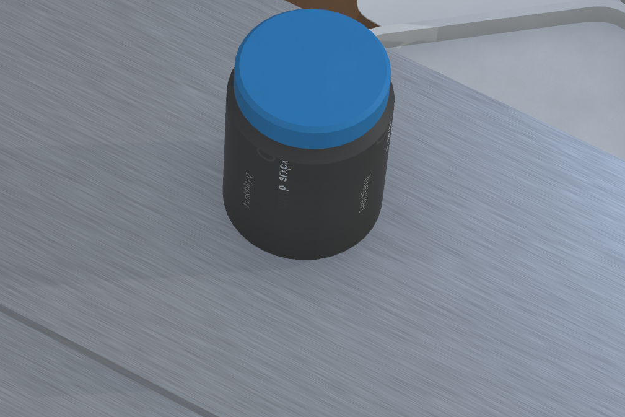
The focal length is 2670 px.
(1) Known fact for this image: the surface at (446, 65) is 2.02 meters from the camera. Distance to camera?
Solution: 2.02 meters from the camera.
